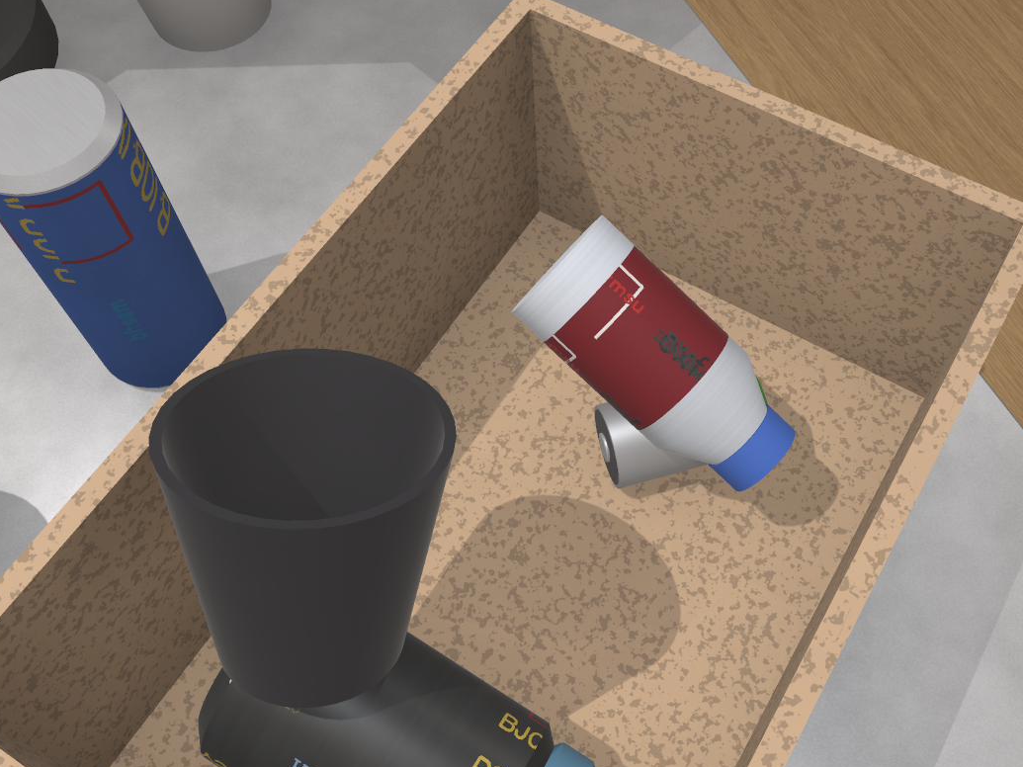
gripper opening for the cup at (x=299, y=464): 68mm
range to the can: 370mm
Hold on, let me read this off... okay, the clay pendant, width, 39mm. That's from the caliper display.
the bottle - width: 44mm
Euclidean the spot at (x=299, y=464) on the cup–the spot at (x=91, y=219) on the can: 116mm
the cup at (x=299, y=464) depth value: 331mm
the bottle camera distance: 372mm
